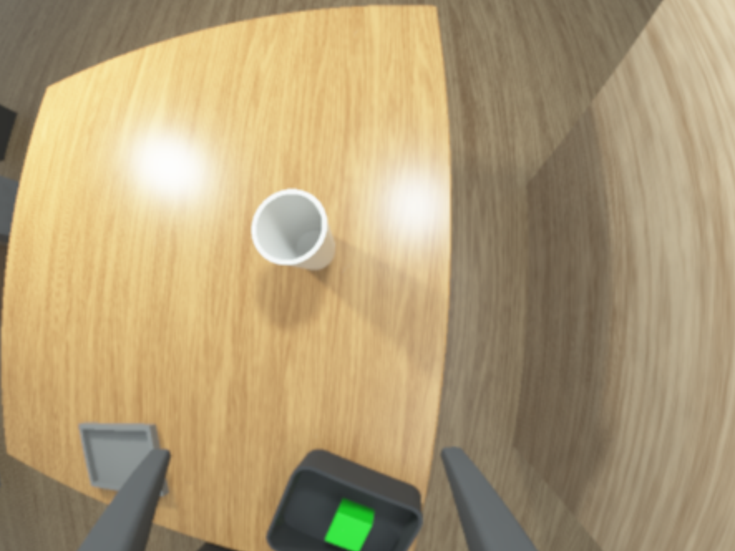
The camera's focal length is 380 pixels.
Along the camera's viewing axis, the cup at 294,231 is 0.427 meters out.
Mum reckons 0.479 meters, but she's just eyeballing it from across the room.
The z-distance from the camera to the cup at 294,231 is 0.427 meters.
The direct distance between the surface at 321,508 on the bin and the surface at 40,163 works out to 0.794 meters.
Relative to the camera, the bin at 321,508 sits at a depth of 0.402 meters.
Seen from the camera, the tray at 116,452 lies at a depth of 0.434 meters.
